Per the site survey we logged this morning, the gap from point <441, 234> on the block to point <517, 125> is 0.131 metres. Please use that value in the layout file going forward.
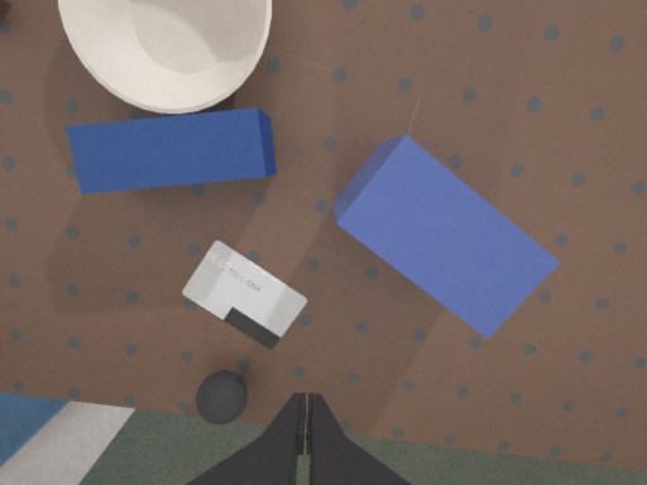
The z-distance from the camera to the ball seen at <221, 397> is 0.276 metres.
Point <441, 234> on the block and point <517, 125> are 0.131 metres apart.
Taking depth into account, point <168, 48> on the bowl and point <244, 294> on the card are 0.182 metres apart.
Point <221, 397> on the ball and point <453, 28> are 0.305 metres apart.
